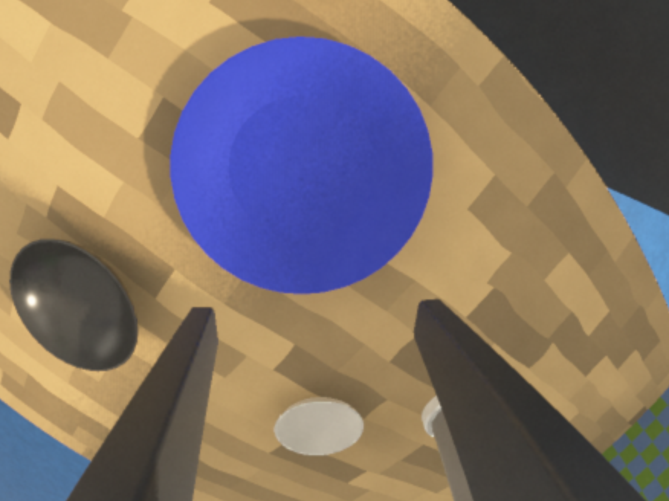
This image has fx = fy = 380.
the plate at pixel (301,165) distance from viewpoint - 34 cm
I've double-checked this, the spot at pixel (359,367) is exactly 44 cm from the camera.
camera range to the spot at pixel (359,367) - 44 cm
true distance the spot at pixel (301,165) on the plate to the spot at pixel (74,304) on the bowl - 32 cm
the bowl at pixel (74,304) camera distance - 37 cm
